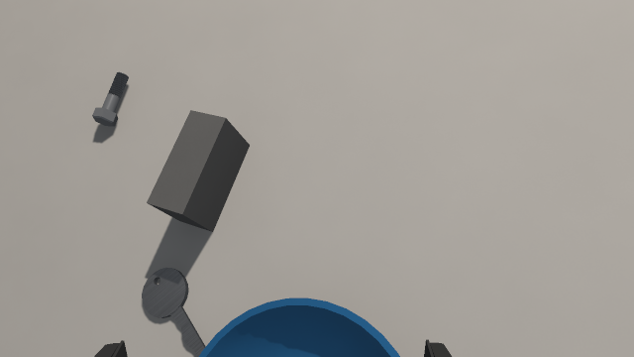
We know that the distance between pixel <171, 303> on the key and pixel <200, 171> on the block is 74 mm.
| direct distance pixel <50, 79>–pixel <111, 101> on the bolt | 77 mm |
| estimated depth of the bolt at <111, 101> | 300 mm |
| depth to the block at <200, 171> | 233 mm |
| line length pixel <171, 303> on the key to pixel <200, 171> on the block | 74 mm |
